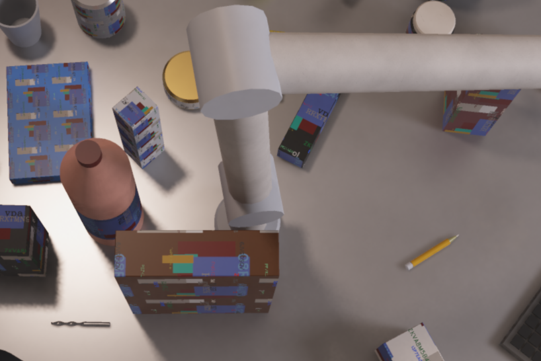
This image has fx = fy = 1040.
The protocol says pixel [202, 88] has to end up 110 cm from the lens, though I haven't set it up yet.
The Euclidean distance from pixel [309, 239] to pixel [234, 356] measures 20 cm.
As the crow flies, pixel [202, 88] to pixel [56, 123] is 69 cm.
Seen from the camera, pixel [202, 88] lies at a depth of 90 cm.
